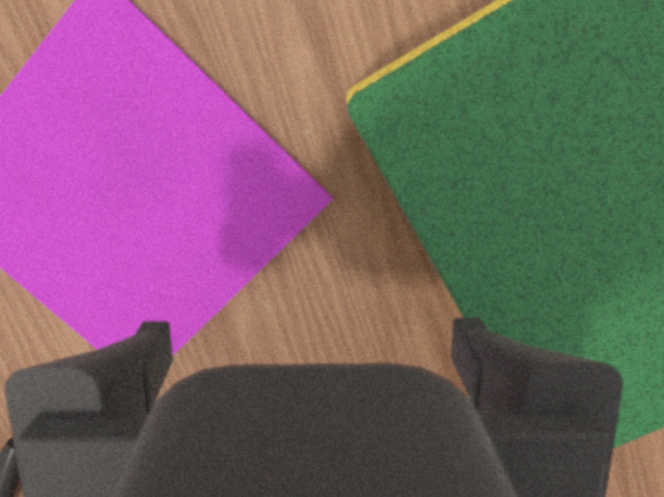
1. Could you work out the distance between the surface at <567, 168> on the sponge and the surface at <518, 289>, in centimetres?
3.1 centimeters
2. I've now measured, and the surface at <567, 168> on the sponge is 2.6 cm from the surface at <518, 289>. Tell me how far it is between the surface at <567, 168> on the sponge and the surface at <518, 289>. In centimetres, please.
2.6 centimeters
